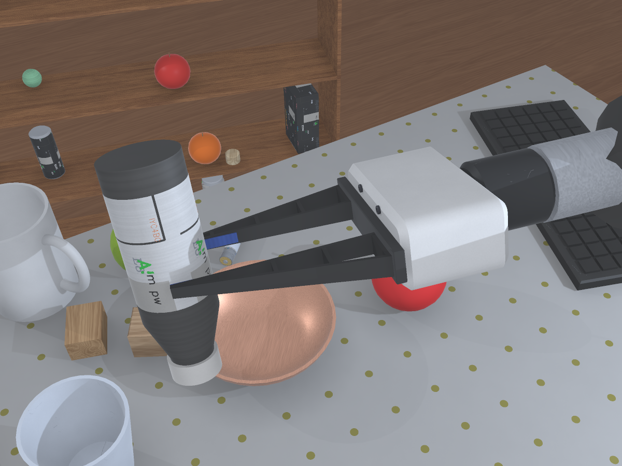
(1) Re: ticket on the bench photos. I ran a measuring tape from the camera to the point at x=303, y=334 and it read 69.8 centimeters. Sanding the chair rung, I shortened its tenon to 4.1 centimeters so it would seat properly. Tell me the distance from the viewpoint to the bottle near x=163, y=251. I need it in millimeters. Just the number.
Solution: 375
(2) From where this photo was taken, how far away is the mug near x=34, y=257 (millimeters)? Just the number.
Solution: 674
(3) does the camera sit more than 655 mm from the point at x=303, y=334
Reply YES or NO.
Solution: YES.
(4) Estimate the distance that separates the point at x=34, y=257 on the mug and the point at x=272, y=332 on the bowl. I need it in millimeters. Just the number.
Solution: 249
